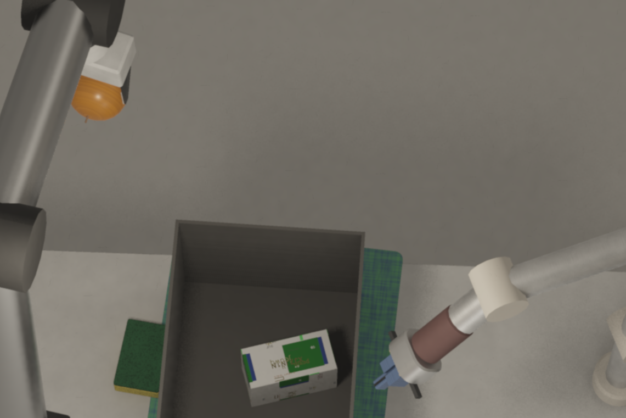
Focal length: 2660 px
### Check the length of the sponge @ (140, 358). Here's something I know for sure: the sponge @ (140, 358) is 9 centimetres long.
9 centimetres.

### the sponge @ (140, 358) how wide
5 centimetres wide.

